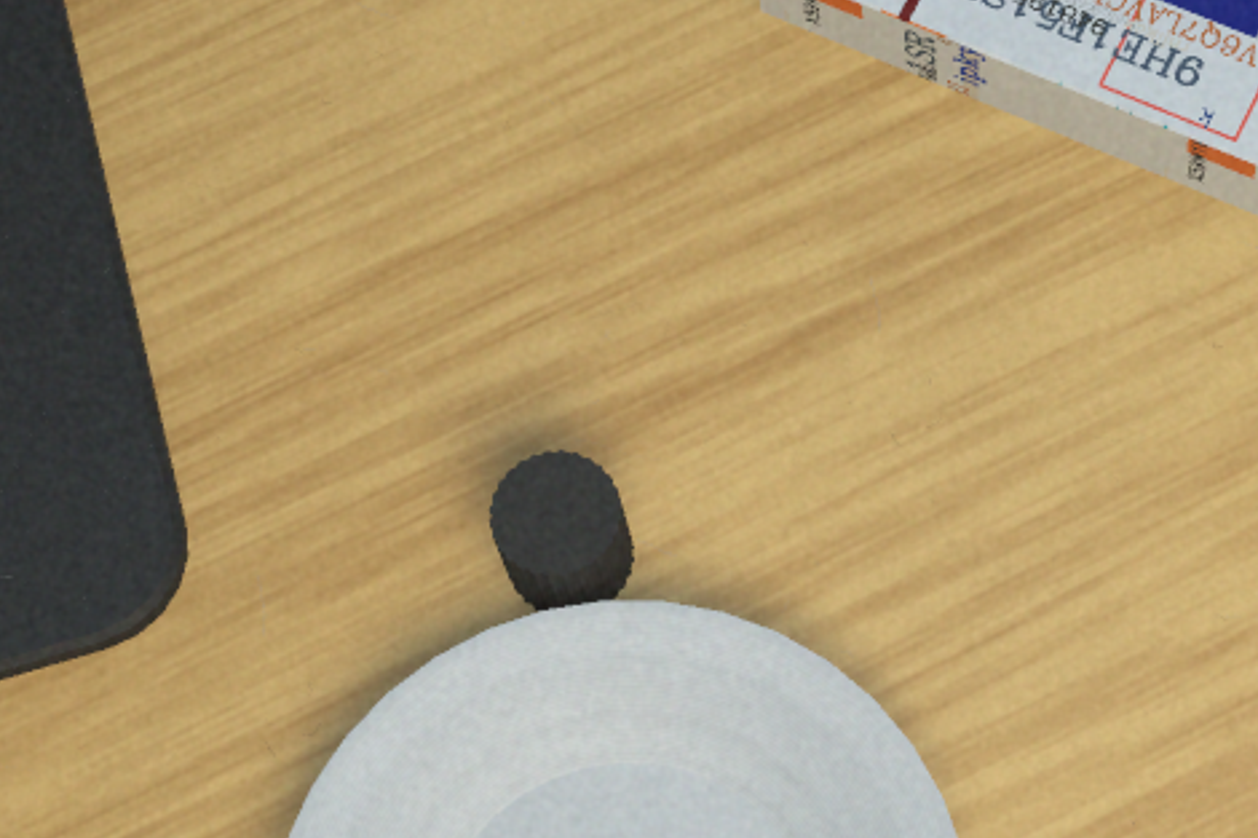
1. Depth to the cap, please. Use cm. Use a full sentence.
Seen from the camera, the cap lies at a depth of 79.4 cm.
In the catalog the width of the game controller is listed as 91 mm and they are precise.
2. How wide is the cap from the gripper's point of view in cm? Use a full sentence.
The width across the cap works out to 3.1 cm.
